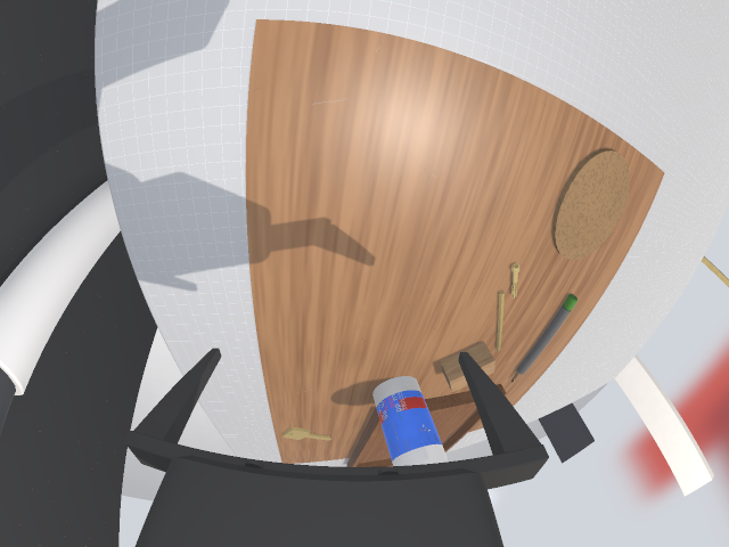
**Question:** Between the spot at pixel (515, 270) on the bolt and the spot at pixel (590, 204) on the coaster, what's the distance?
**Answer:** Somewhere around 8 cm.

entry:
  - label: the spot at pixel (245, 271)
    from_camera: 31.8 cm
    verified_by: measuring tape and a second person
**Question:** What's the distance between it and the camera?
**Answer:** The camera is 31.8 cm from the spot at pixel (245, 271).

